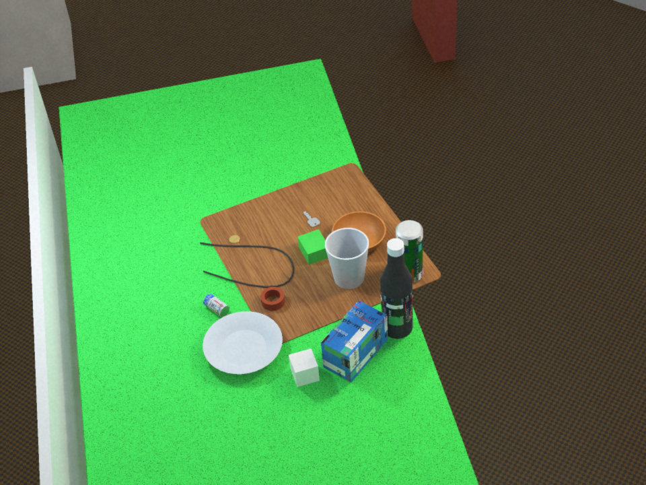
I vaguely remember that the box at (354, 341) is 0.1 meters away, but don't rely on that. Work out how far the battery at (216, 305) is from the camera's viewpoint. 2.1 meters
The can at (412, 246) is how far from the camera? 2.1 meters
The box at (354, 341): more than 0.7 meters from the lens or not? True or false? true
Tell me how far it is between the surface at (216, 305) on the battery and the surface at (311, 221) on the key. 0.3 meters
